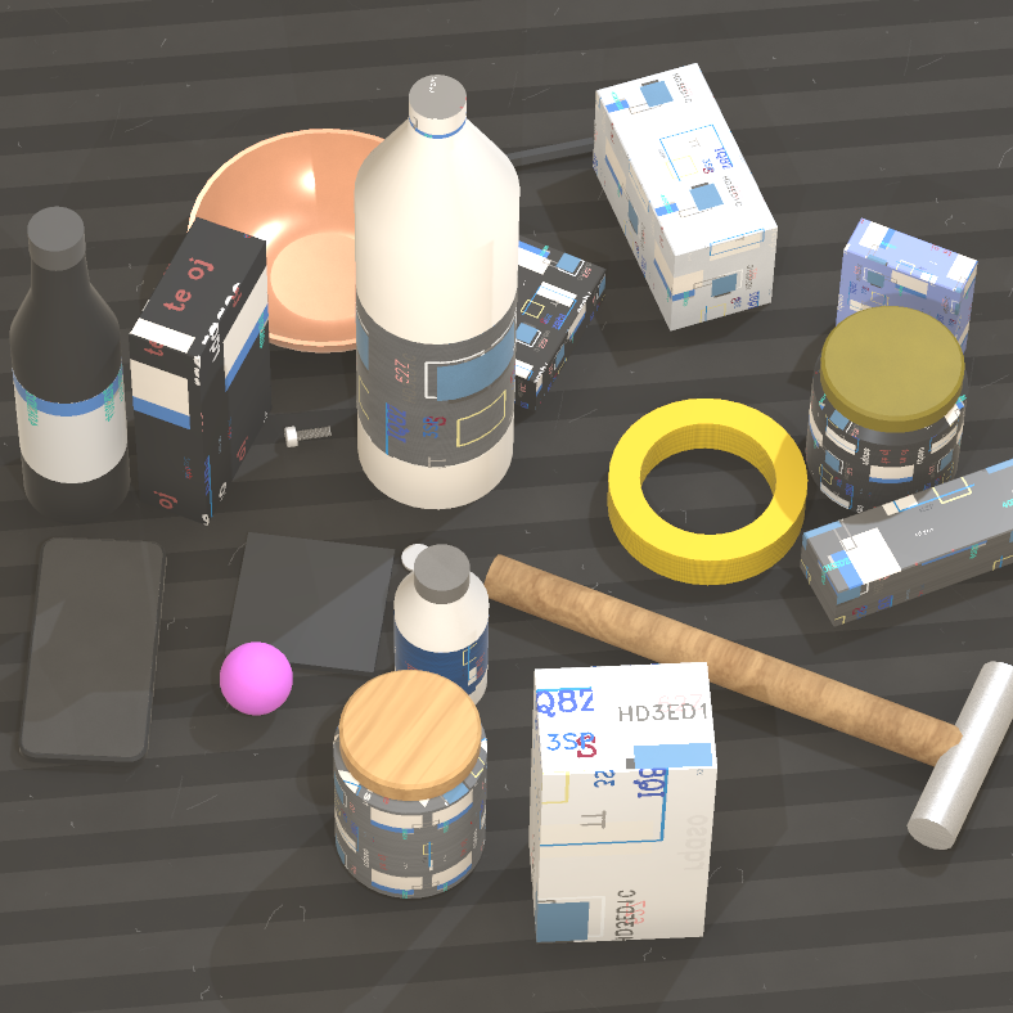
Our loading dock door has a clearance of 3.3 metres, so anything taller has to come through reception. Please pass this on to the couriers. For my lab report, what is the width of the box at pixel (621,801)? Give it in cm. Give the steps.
Distance ≈ 284.3 cm
Edges: (530, 806), (713, 798)
Apparent span = √((713 − 530)² + (806 − 798)²) = 183 px
Focal length ≈ 5570 px
True span = distance × apparent span ÷ focal length = 284.3 × 183 ÷ 5570 = 9.3 cm
